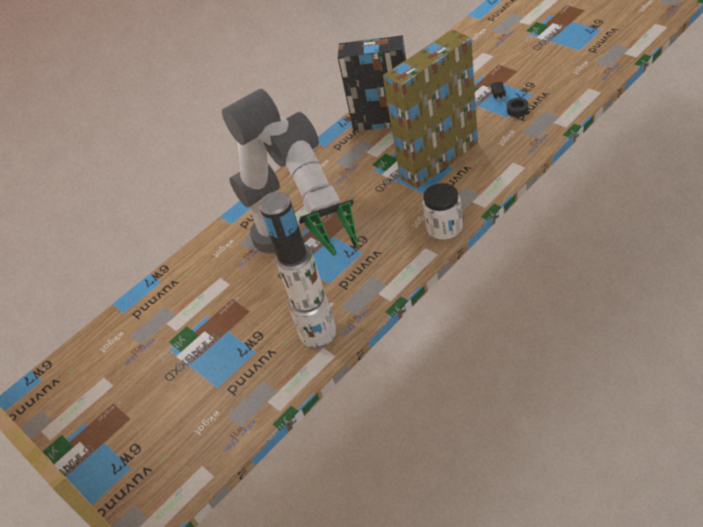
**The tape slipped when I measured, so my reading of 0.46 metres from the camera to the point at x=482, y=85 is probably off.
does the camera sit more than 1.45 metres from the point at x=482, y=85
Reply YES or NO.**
YES

